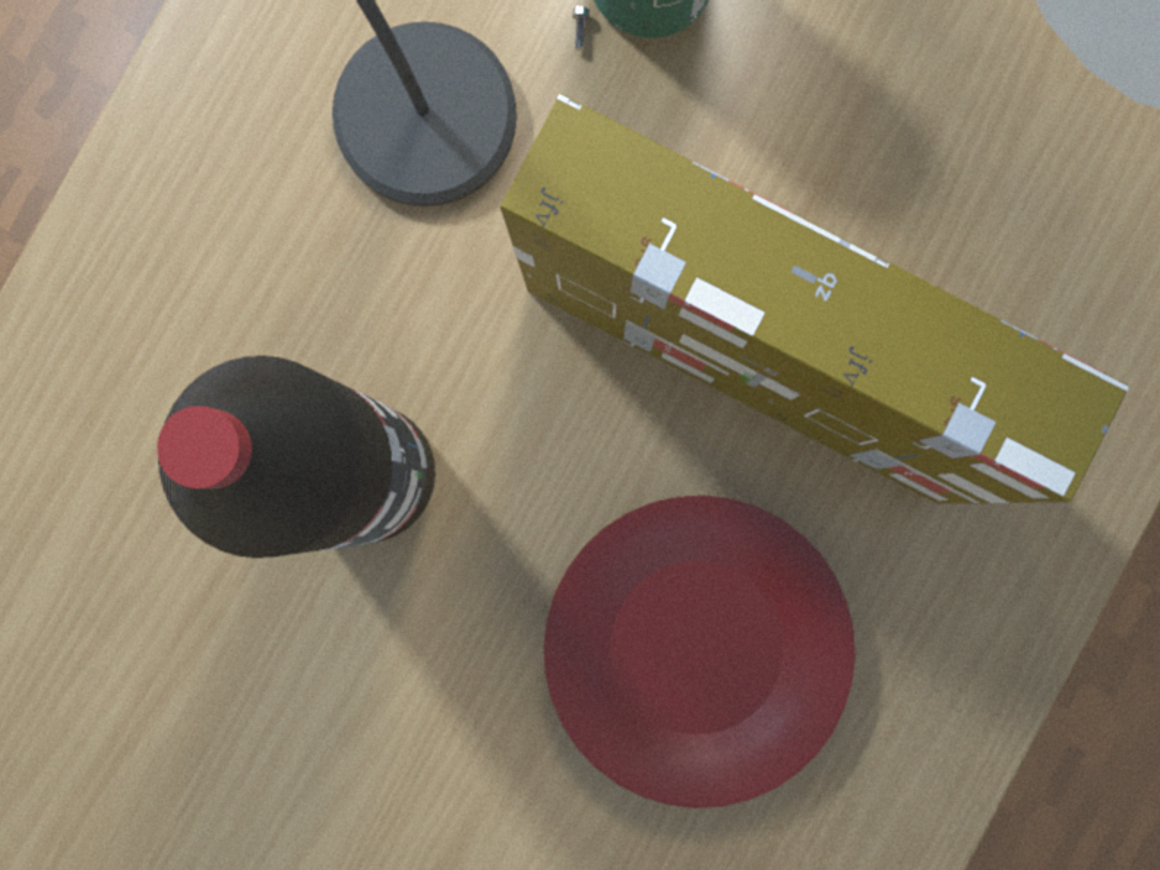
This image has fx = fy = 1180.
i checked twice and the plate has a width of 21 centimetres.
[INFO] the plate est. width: 21 centimetres
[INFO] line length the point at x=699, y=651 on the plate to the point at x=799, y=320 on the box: 30.2 centimetres
